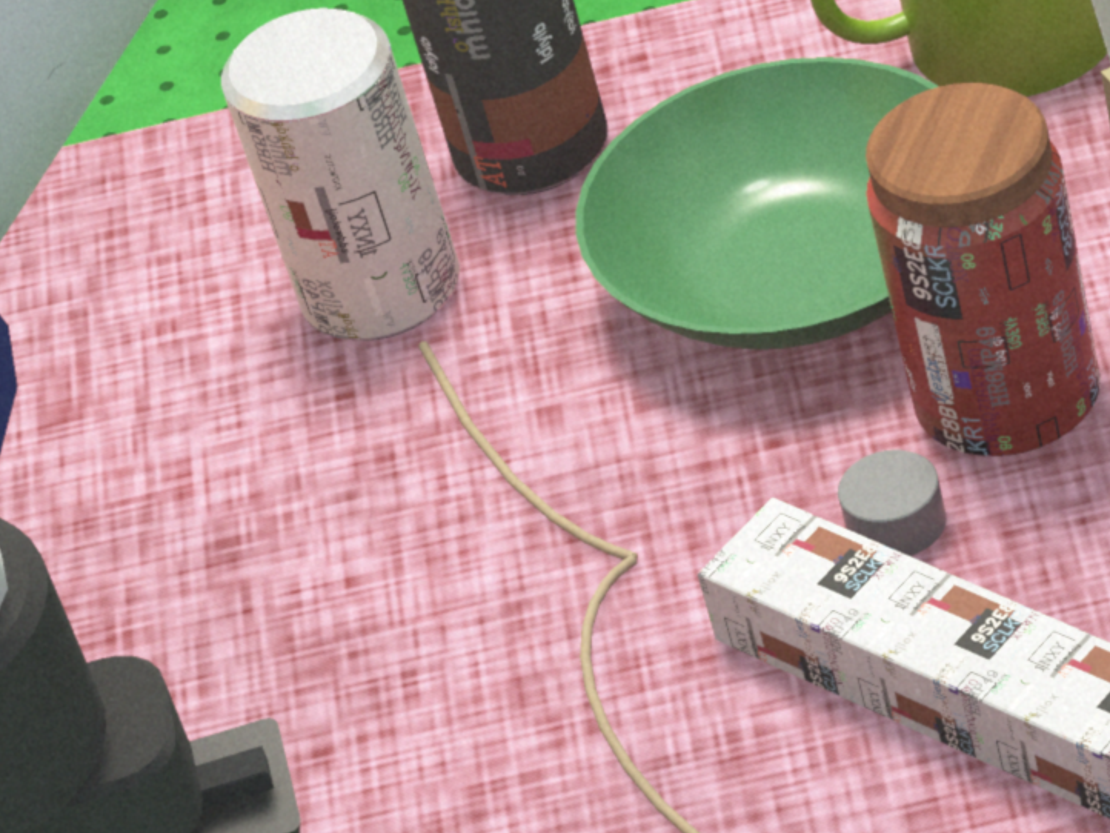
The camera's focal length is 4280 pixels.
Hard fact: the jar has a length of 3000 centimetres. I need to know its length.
About 14 centimetres, going by the photo. Is 3000 centimetres a typo?

